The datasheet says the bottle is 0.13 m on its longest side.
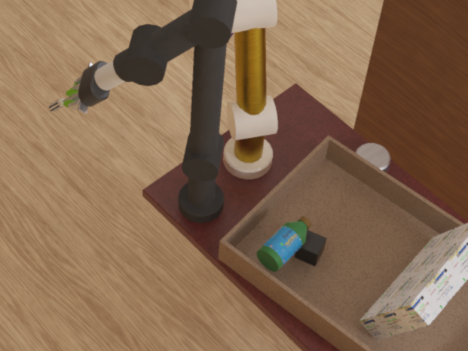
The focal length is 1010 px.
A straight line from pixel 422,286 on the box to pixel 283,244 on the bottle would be 0.28 m long.
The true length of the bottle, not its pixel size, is 0.13 m.
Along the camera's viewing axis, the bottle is 1.92 m out.
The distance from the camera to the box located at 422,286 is 1.78 m.
